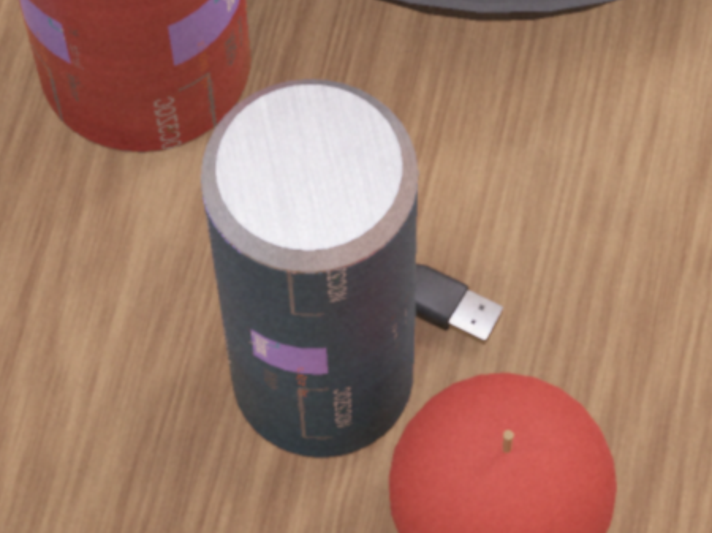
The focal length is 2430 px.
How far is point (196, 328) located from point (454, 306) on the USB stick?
about 3 inches
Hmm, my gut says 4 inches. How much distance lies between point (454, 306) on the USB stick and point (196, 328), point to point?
about 3 inches
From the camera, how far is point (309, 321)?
about 24 inches
